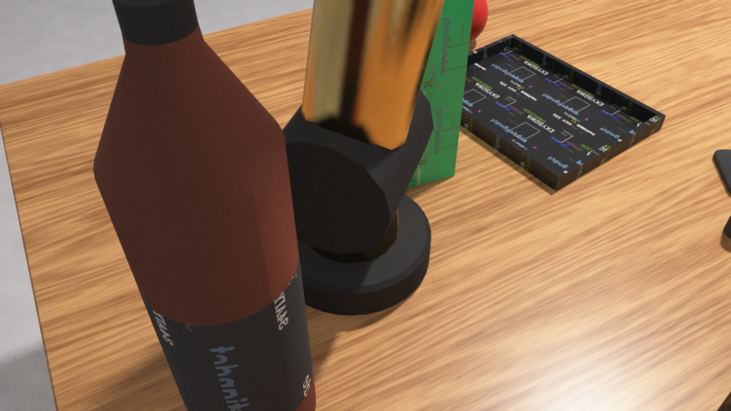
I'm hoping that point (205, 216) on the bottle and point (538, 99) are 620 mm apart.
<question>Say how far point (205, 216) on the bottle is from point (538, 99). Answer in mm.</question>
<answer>547</answer>
